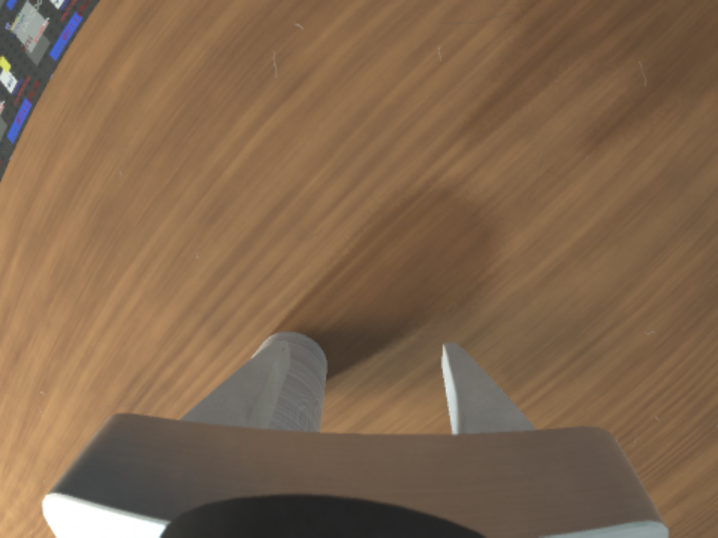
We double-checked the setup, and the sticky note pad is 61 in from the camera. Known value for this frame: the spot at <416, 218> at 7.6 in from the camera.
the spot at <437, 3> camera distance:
6.3 in
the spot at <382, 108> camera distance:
7 in
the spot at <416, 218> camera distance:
7.6 in
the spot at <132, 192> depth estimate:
7.9 in
